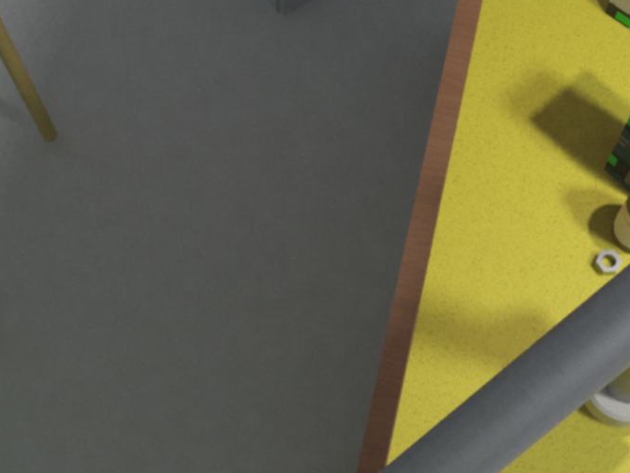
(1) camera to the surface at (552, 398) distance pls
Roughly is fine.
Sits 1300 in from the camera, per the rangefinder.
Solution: I think there's been a mix-up: it looks like 28 in, not 1300 in.
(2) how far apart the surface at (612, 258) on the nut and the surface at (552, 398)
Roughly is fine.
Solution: 23 in.
